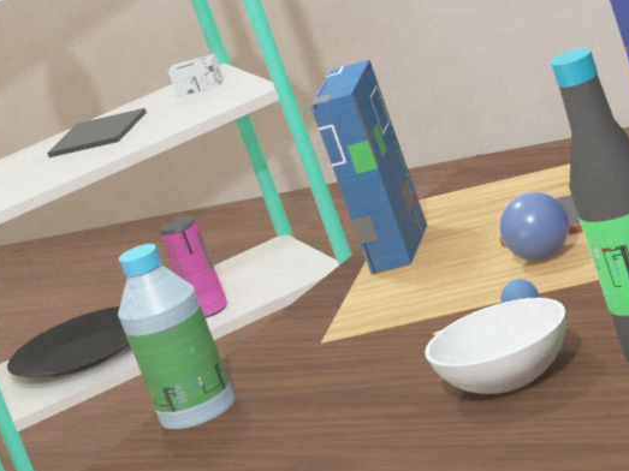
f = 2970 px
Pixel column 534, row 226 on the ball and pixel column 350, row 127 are 0.6 feet apart.
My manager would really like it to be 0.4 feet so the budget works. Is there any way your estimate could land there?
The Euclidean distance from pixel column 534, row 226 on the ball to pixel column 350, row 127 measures 0.6 feet.
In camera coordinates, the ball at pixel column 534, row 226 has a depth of 7.8 feet.
